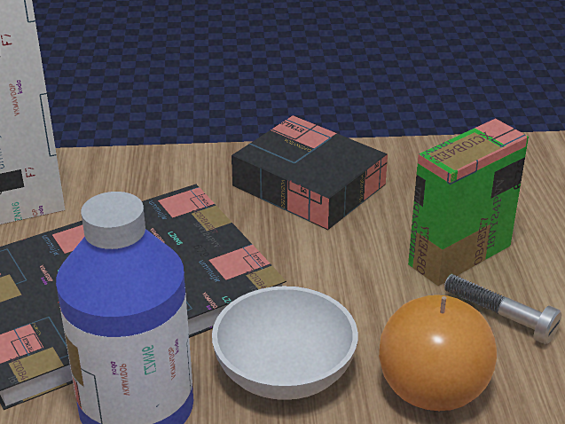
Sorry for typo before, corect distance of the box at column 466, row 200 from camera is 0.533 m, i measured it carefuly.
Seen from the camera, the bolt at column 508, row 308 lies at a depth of 0.523 m.
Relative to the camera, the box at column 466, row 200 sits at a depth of 0.533 m.
